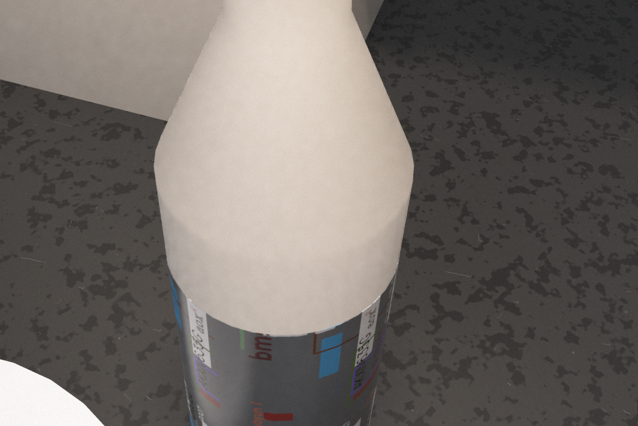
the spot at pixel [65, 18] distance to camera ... 0.496 m
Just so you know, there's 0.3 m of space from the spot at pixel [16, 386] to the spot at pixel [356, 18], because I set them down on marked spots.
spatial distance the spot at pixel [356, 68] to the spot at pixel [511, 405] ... 0.261 m
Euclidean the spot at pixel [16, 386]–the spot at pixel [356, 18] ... 0.3 m
